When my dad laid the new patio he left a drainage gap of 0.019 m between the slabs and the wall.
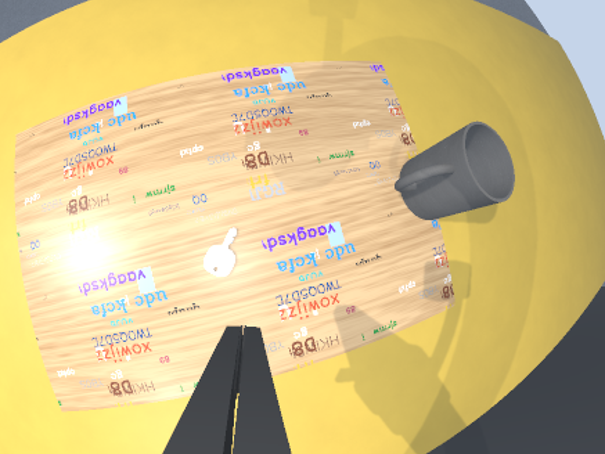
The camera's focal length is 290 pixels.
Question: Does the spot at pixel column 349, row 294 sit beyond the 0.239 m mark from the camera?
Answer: Yes

